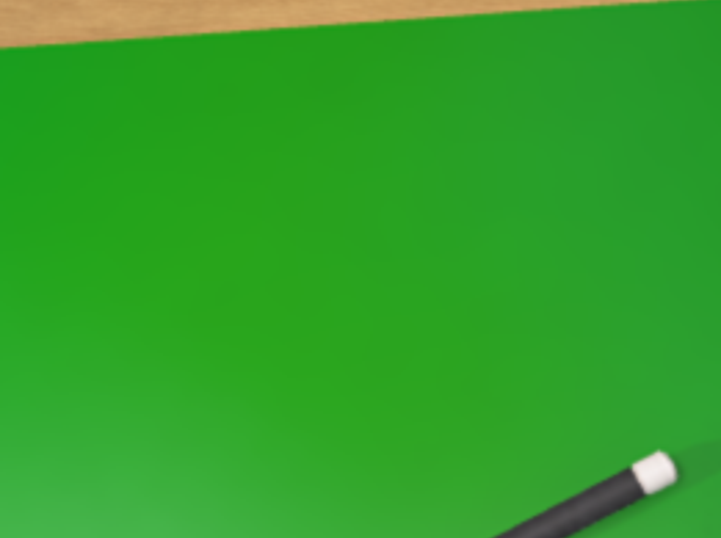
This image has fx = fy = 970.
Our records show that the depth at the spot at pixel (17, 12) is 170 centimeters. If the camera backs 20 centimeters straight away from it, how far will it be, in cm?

190 centimeters.

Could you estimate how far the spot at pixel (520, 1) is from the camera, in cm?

Around 140.1 centimeters.

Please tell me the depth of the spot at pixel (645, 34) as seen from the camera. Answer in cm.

Around 28.5 centimeters.

